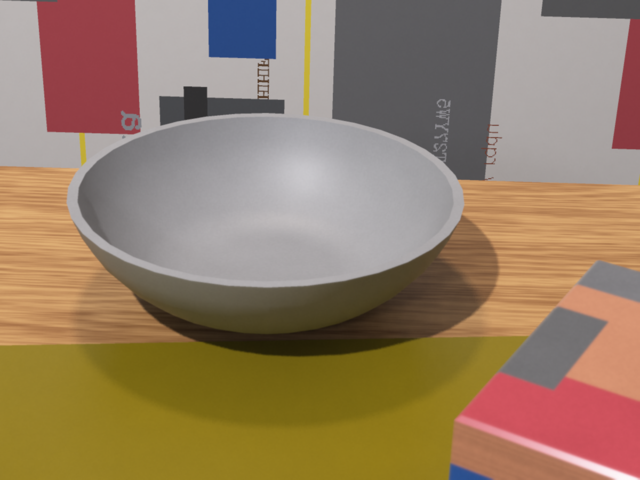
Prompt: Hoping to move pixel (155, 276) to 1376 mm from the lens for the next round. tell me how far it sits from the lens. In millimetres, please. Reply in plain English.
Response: Pixel (155, 276) sits about 322 mm away.

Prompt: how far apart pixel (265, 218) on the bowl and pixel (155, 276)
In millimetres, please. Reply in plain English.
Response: About 89 mm.

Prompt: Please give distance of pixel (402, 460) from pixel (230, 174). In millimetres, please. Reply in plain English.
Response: Close to 135 mm.

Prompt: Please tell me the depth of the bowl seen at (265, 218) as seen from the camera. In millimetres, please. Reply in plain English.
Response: It's 407 mm away.

